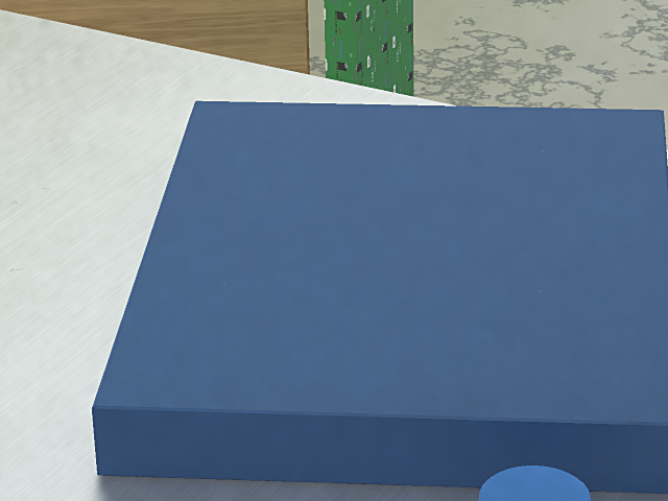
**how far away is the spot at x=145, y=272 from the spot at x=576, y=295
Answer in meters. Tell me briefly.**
0.161 meters or so.

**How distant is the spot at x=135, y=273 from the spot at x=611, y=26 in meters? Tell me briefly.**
Approximately 2.395 meters.

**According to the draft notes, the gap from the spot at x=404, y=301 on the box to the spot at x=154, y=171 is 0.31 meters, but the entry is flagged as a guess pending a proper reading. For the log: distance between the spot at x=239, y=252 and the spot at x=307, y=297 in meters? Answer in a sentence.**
It comes to 0.045 meters.

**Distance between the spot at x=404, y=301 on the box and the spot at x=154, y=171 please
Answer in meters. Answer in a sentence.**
I get 0.198 meters.

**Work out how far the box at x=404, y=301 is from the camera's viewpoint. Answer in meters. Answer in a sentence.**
I'd say 0.861 meters.

